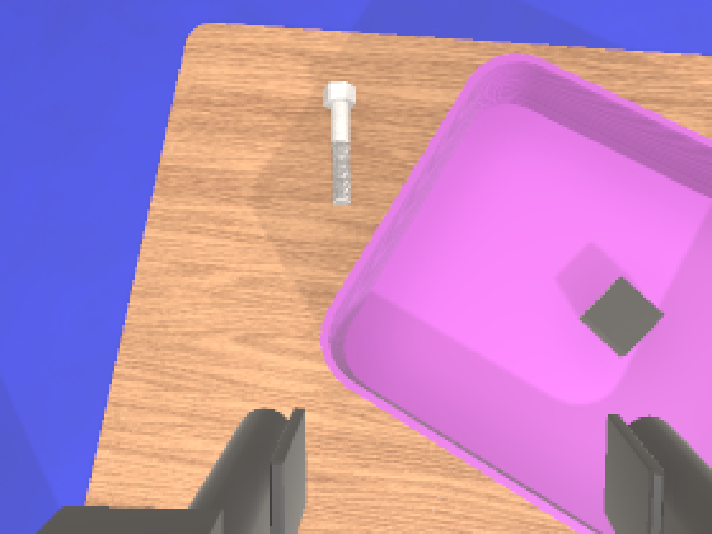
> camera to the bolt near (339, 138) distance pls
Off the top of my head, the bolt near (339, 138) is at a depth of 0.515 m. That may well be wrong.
0.435 m
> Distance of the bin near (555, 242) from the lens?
0.418 m
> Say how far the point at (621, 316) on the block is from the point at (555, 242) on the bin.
0.057 m
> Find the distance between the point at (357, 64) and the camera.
0.46 m
